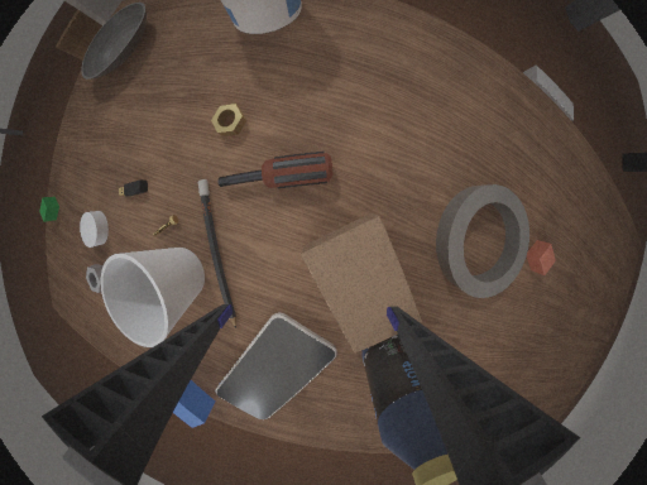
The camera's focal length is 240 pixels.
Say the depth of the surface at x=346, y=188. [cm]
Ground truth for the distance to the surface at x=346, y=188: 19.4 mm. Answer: It looks closer to 19.4 centimetres, so I'd double-check that 19.4 mm.
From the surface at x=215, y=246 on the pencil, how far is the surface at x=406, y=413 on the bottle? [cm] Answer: roughly 19.9 centimetres
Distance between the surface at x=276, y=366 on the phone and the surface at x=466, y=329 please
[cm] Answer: roughly 21.3 centimetres
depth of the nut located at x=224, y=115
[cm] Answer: roughly 17.6 centimetres
